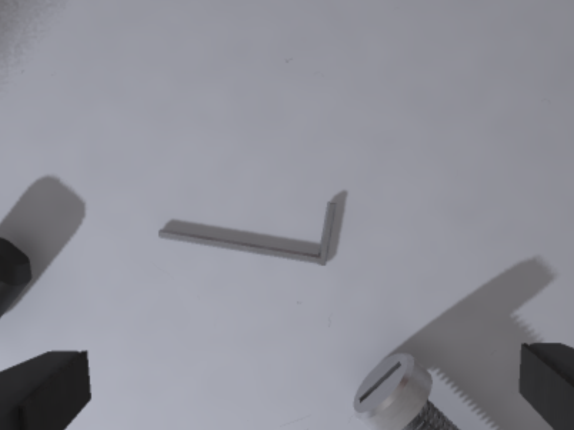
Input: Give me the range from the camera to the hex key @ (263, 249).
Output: 0.19 m, roughly.
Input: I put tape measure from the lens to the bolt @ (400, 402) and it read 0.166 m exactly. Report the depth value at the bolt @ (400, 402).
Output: It's 0.166 m away.
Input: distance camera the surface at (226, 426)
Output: That's 0.202 m.
